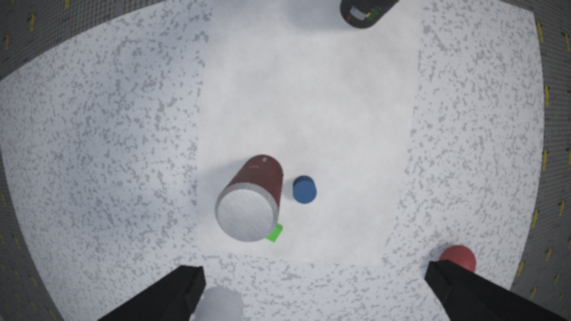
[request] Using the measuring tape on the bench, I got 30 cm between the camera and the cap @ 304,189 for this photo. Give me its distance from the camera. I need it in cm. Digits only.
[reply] 30
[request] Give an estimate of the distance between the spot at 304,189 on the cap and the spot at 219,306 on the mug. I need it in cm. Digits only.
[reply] 21.4
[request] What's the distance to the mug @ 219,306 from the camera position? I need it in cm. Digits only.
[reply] 32.2
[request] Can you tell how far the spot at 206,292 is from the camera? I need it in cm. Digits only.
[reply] 35.9
